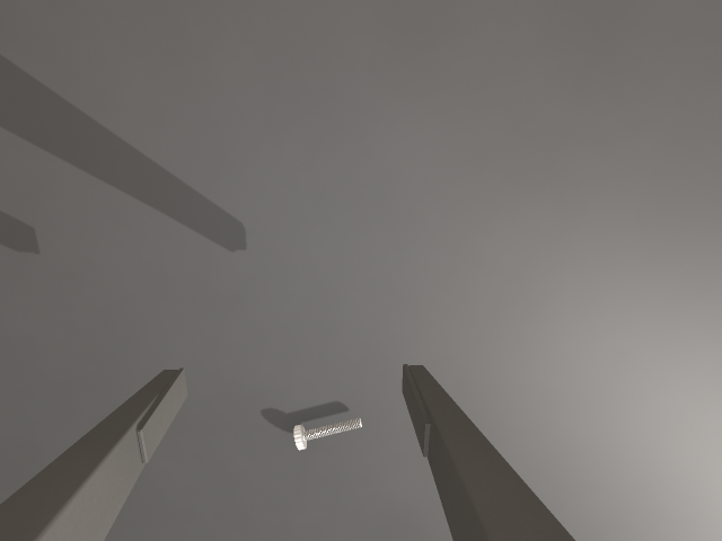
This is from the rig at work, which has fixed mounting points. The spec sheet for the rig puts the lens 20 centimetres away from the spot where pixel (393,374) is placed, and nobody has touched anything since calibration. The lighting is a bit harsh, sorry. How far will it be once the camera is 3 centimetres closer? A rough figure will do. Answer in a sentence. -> That would be 17 centimetres.
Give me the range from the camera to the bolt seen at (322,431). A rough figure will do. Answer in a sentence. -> The camera is 20 centimetres from the bolt seen at (322,431).
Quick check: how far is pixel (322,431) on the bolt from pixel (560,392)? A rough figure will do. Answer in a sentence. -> It comes to 13 centimetres.
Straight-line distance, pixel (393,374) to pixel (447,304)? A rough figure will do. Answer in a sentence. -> I get 5 centimetres.
